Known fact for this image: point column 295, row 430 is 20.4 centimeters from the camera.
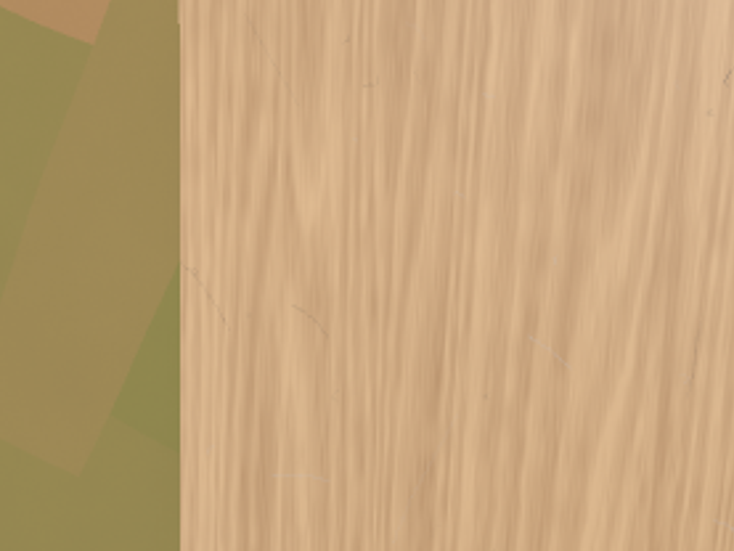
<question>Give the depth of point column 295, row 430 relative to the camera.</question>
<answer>20.4 centimeters</answer>
